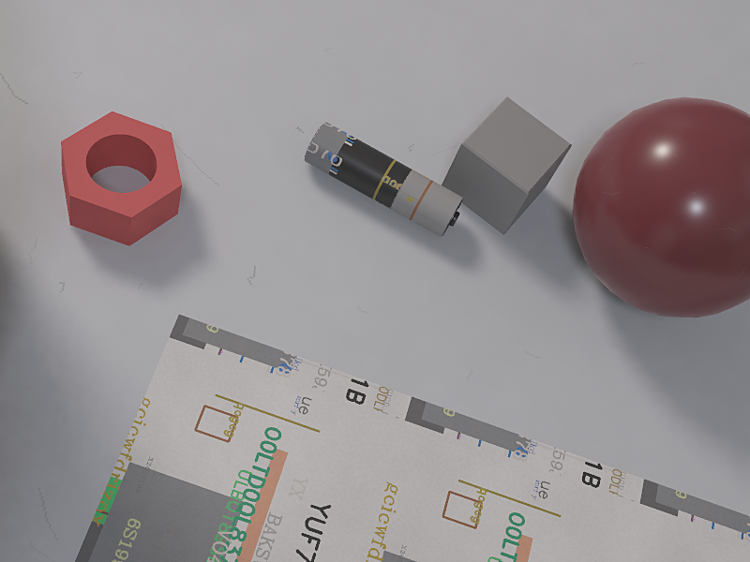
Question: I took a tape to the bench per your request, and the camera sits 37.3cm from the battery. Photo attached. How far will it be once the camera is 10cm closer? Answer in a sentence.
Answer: That would be 27.3cm.

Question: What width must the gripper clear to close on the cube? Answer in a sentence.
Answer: Measured across, the cube comes to 2.9cm.

